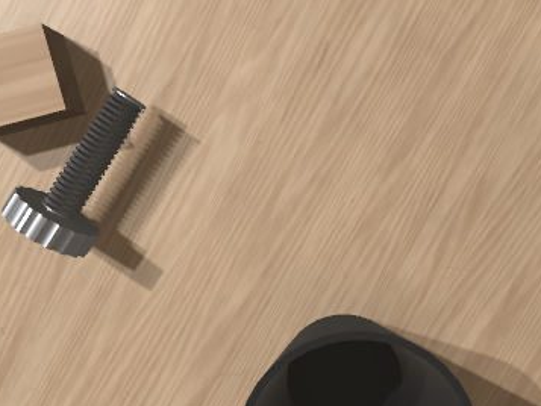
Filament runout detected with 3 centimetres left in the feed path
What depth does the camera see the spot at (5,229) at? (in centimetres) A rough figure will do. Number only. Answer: 29
